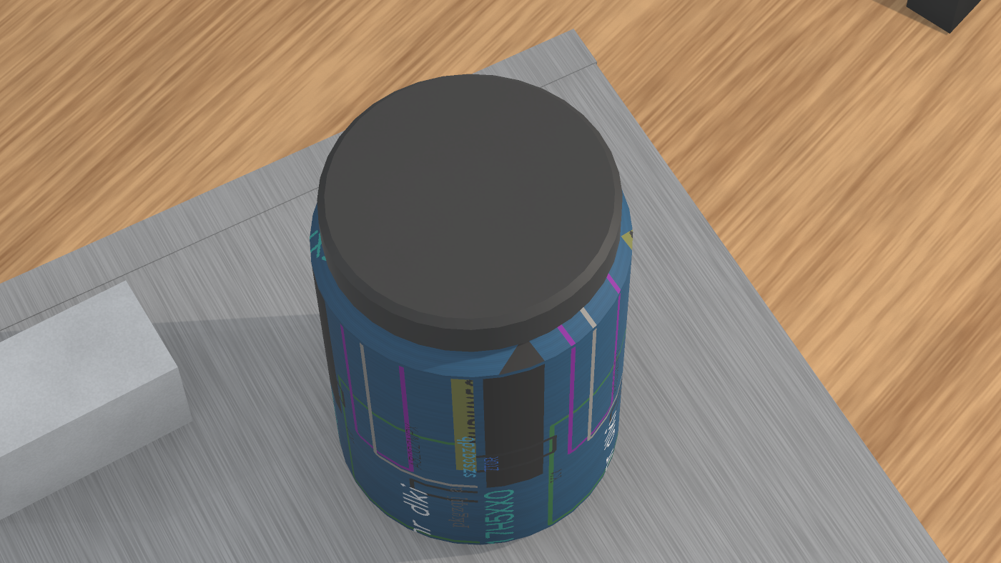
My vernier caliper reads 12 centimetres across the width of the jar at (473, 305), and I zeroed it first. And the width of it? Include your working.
Actual size ≈ 12.0 cm (from the question)
No estimate is needed, so the answer is 12.0 cm.
